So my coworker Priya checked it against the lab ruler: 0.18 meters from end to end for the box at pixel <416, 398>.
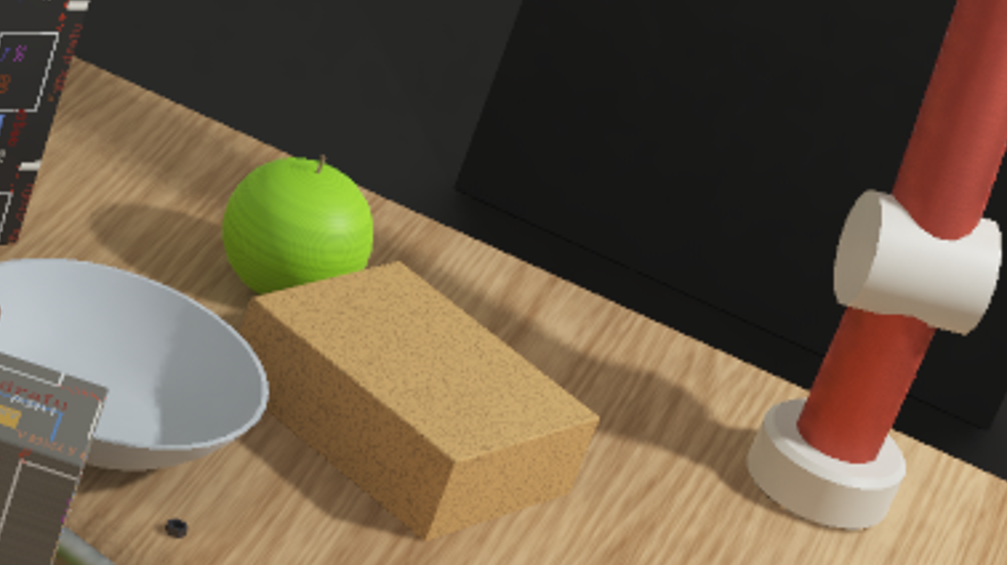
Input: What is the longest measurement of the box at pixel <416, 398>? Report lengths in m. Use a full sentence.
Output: The span of the box at pixel <416, 398> along its longest direction is 0.18 meters.
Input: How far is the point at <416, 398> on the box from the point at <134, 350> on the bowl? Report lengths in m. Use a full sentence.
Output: The segment joining the point at <416, 398> on the box and the point at <134, 350> on the bowl has a length of 0.15 meters.
